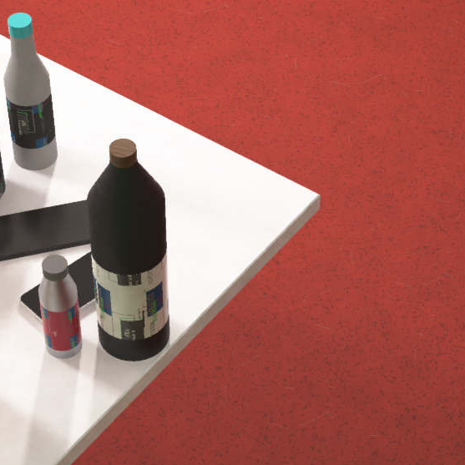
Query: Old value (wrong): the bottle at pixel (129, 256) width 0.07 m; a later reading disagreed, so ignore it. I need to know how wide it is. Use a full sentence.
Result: The width across the bottle at pixel (129, 256) works out to 0.09 m.
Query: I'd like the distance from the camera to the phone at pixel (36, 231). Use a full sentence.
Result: Seen from the camera, the phone at pixel (36, 231) lies at a depth of 2.01 m.
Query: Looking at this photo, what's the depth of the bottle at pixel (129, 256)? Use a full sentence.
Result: The camera is separated from the bottle at pixel (129, 256) by 1.74 m.
